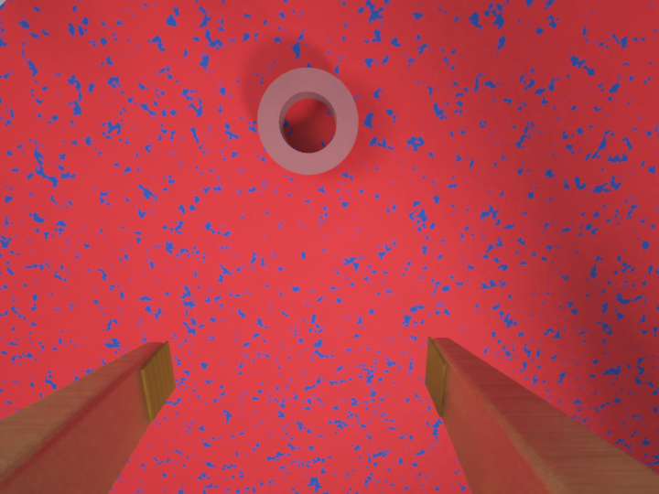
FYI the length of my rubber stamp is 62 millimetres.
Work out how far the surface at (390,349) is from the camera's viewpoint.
235 millimetres
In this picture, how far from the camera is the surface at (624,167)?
207 millimetres
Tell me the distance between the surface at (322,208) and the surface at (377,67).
88 millimetres
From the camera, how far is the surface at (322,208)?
210 millimetres
